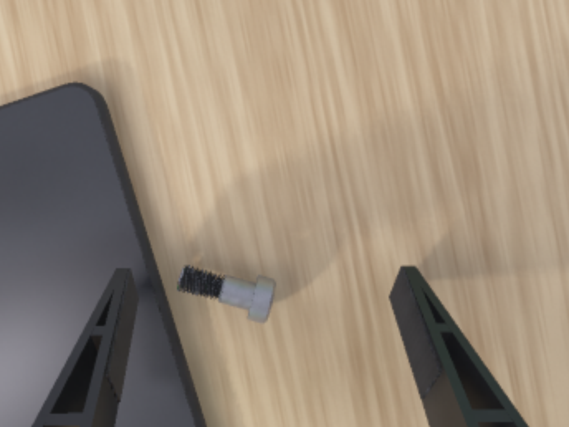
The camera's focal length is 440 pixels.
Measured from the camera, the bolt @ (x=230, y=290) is 0.147 metres away.
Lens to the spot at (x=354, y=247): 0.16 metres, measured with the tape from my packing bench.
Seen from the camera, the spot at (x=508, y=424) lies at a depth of 0.113 metres.
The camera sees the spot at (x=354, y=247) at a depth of 0.16 metres.
